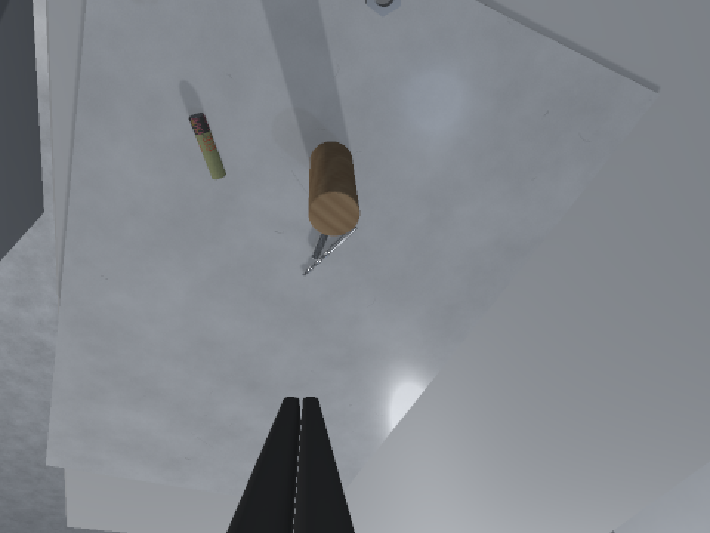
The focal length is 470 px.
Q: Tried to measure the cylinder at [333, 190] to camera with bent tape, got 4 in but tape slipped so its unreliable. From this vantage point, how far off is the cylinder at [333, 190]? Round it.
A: 11 in.
